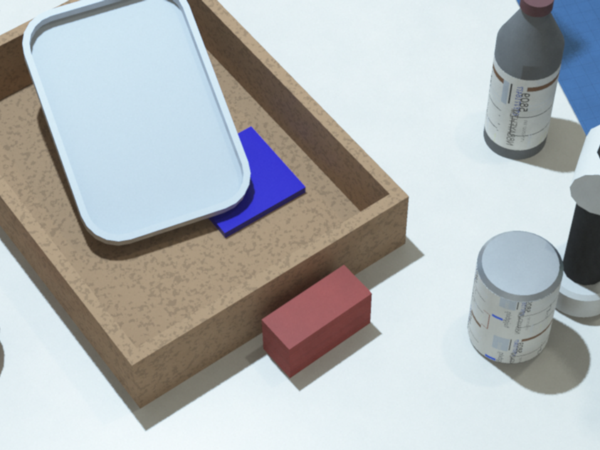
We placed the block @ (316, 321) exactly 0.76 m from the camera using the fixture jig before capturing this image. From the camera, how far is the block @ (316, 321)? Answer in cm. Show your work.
Depth ≈ 76.0 cm (as stated)
No estimate is needed, so the answer is 76.0 cm.
